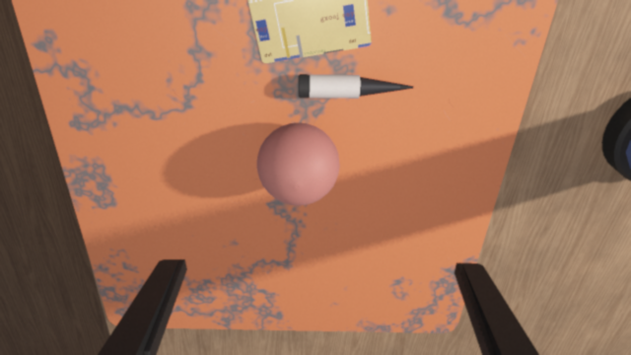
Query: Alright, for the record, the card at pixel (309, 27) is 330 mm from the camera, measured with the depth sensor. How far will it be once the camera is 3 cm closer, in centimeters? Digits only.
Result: 30
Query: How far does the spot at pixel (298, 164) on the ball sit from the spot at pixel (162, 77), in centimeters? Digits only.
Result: 13.2
